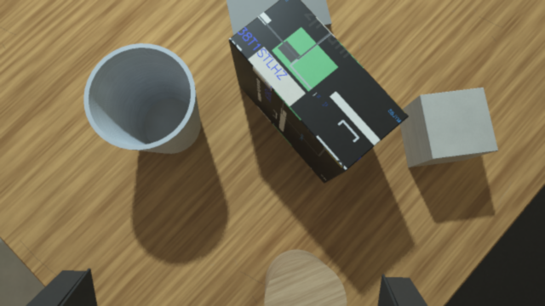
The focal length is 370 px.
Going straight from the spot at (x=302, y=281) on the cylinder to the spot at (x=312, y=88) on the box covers 12 centimetres.
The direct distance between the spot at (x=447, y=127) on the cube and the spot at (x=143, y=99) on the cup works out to 24 centimetres.
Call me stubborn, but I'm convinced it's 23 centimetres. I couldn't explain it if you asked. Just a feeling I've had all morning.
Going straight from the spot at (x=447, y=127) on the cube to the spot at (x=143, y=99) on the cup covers 24 centimetres.
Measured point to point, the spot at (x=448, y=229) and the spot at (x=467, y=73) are 14 centimetres apart.
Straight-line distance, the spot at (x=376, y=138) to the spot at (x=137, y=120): 19 centimetres.
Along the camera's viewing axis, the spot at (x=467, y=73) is 33 centimetres out.
